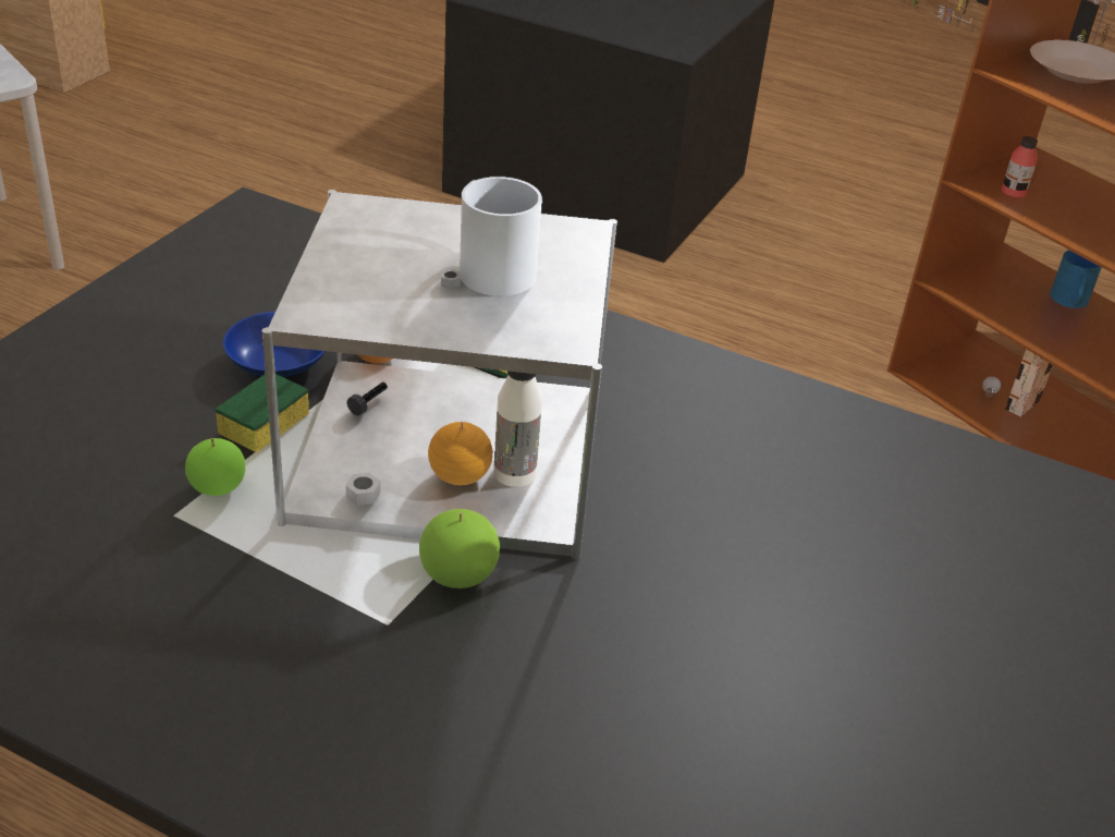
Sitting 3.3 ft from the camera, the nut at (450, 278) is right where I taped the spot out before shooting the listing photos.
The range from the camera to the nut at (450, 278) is 3.3 ft.
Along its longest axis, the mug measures 0.3 ft.
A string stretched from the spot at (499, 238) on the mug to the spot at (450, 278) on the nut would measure 0.2 ft.
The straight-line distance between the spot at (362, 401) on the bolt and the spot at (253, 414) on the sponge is 0.3 ft.
